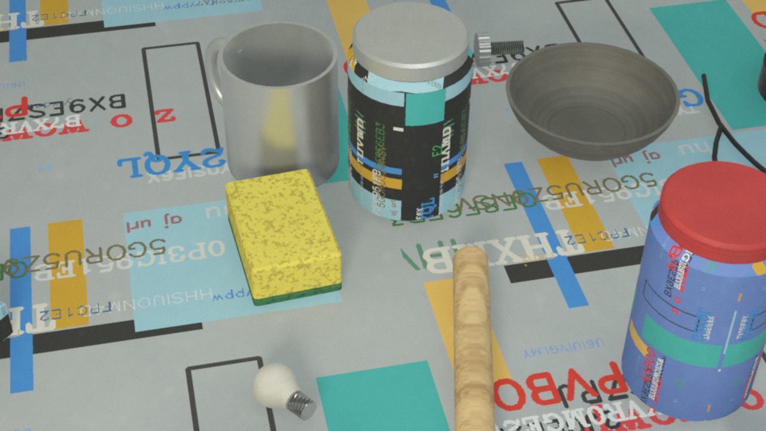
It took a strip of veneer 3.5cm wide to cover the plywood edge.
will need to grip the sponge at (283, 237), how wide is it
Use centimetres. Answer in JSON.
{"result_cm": 6.8}
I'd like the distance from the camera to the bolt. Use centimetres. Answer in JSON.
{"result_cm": 108.9}
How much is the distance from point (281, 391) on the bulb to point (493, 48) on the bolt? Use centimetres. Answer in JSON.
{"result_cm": 41.6}
